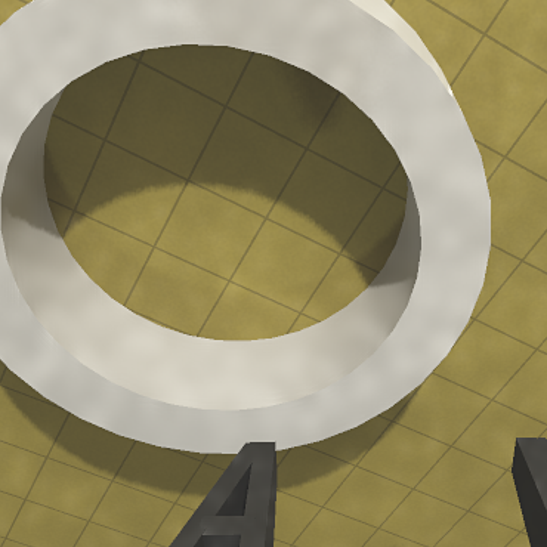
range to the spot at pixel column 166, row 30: 0.116 m.
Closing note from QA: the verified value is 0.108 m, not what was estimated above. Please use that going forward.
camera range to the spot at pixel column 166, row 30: 0.108 m.
